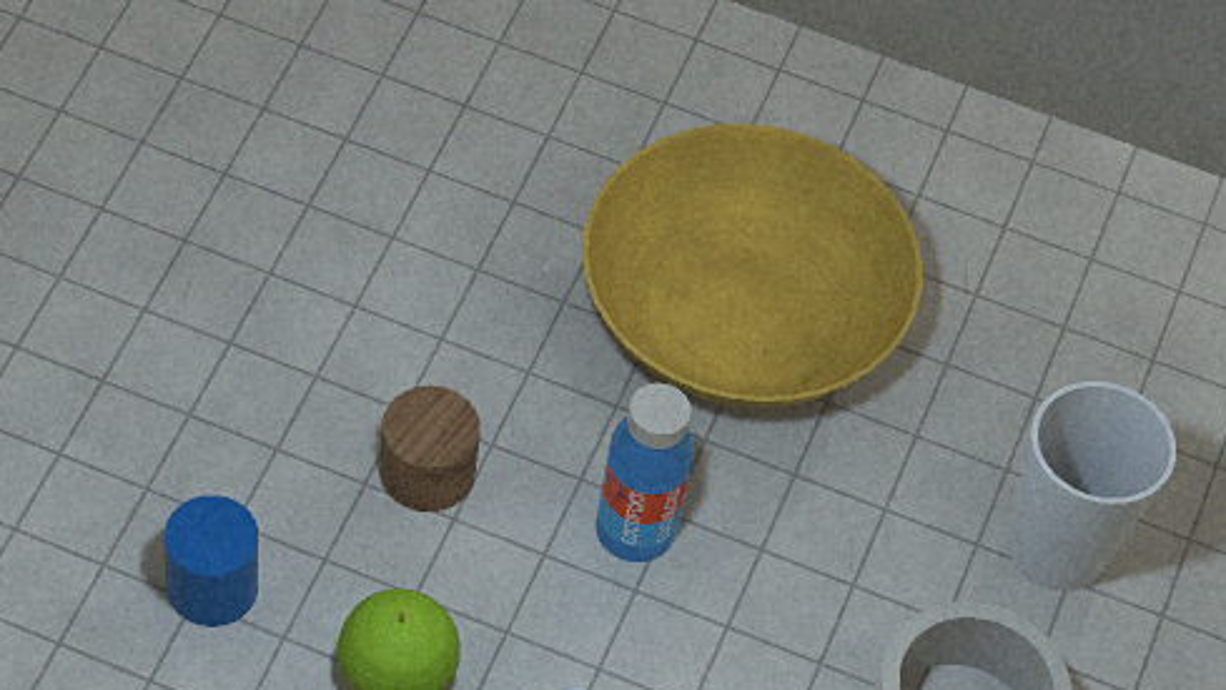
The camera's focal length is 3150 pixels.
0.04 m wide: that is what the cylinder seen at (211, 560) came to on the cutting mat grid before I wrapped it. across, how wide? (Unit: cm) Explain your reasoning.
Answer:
Physical span ≈ 4.0 cm (from the question)
So the width is 4.0 cm.
